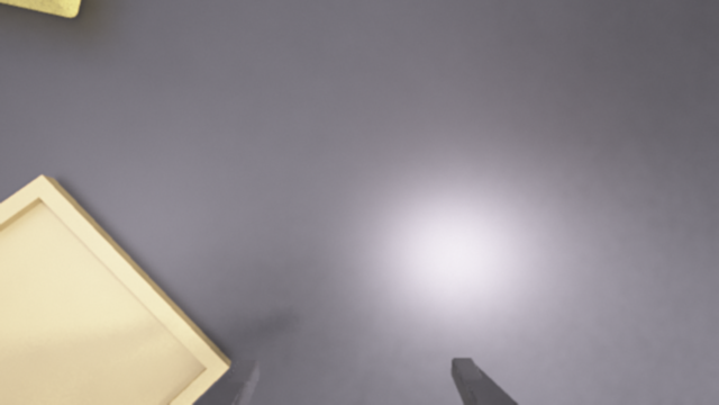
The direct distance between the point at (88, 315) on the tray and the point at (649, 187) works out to 40 cm.
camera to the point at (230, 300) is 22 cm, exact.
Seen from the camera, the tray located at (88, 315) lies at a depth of 20 cm.
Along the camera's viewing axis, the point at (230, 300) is 22 cm out.
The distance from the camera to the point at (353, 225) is 24 cm.
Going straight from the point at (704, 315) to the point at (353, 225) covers 30 cm.
